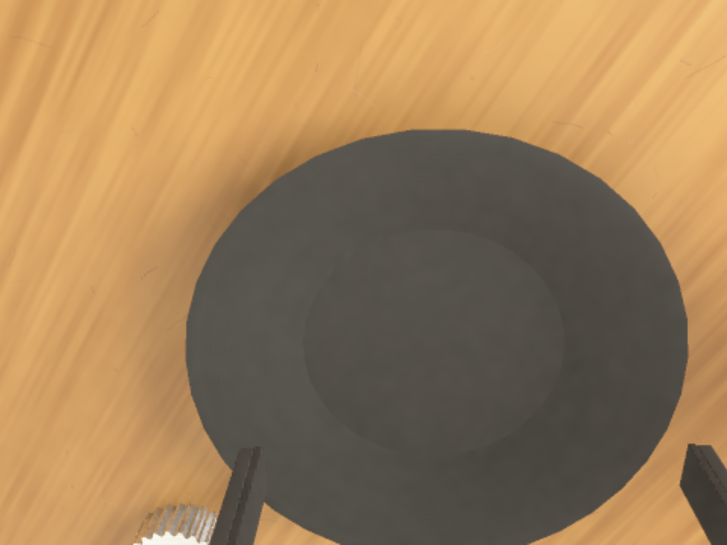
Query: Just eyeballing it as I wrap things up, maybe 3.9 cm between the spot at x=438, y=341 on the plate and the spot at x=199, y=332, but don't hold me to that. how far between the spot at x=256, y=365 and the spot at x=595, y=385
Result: 10 cm
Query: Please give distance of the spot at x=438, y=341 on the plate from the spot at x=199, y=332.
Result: 6.9 cm
